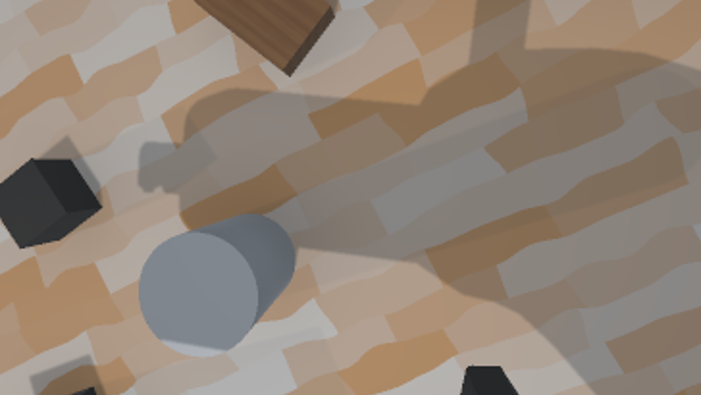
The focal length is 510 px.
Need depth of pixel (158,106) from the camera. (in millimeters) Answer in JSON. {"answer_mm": 218}
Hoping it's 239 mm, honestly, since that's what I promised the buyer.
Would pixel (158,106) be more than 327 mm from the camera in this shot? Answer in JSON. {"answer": false}
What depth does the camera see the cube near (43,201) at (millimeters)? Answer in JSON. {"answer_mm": 196}
